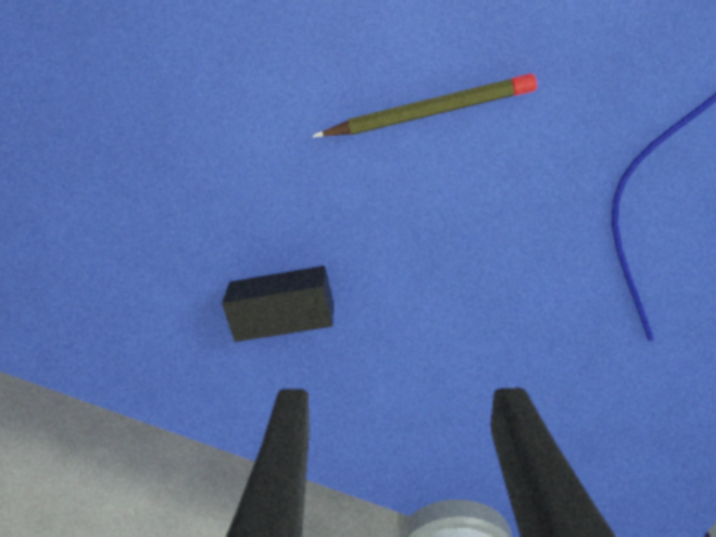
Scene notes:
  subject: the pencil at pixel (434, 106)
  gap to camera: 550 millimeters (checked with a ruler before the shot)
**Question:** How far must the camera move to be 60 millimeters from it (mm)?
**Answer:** 490 millimeters

